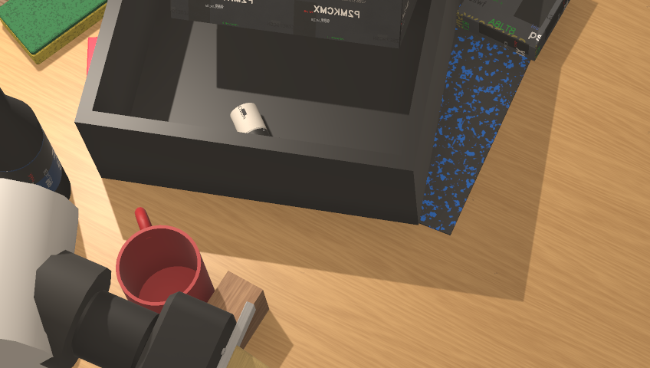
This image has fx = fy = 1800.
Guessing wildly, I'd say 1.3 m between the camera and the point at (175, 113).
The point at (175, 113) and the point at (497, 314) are 0.4 m apart.
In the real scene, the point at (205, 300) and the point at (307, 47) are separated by 0.3 m, point to point.
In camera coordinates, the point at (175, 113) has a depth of 1.7 m.
